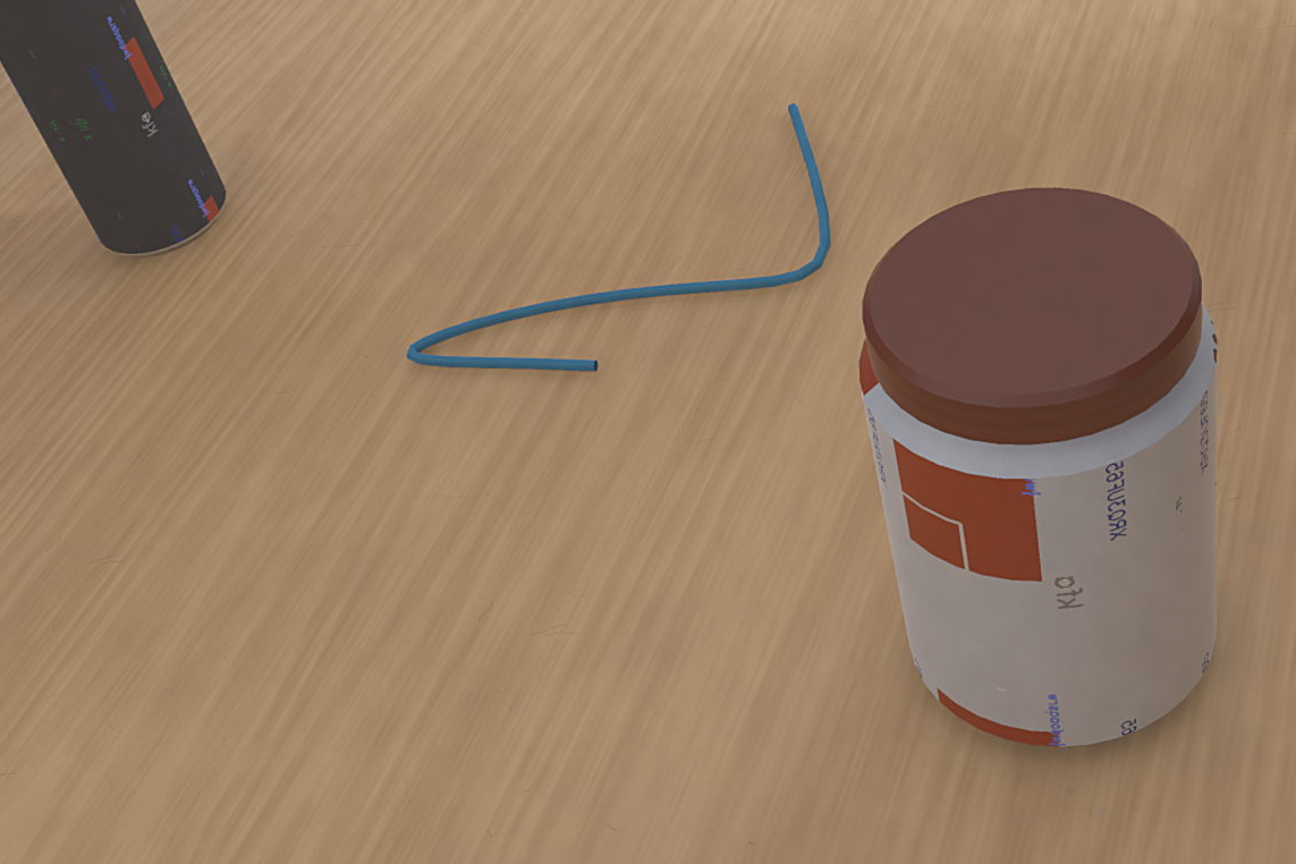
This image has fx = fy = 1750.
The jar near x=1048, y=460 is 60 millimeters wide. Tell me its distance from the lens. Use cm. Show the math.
True size = 6.0 cm (your figure)
Endpoints: (875, 467), (1216, 467)
Size in pixels = 1216 − 875 = 341 px
Depth = focal length × true size / size in pixels = 1750 × 6.0 / 341 = 30.8 cm
